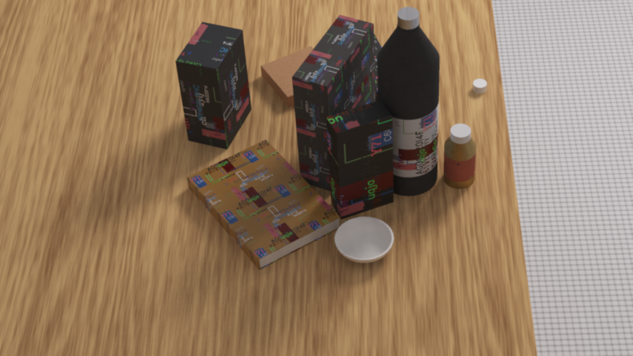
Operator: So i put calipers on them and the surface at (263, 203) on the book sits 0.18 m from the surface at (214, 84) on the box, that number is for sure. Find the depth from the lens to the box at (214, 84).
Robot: around 1.83 m
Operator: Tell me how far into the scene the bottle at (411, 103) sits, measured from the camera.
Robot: around 1.71 m
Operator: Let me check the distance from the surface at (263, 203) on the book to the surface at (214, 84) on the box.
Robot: 0.18 m
